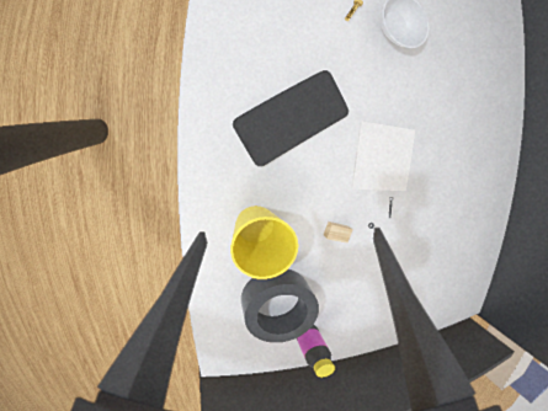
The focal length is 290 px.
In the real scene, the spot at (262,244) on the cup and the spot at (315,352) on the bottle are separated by 19.7 cm, point to point.
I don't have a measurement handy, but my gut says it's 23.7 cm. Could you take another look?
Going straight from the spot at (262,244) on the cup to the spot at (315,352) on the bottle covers 19.7 cm.
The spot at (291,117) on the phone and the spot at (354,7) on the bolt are 19 cm apart.
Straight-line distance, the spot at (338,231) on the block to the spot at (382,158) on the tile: 13.1 cm.
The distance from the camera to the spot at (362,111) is 39.6 cm.
